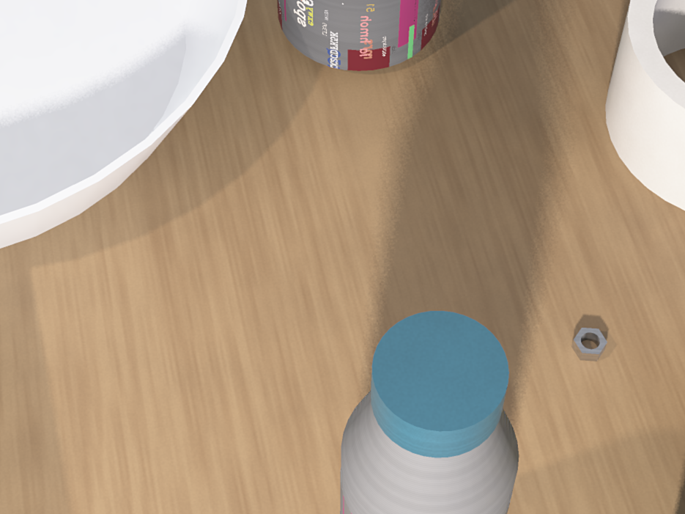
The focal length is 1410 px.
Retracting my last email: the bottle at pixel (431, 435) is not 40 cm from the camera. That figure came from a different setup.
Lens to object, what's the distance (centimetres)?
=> 30.1 cm
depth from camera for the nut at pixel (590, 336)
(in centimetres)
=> 46.4 cm
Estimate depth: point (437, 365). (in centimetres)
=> 30.8 cm
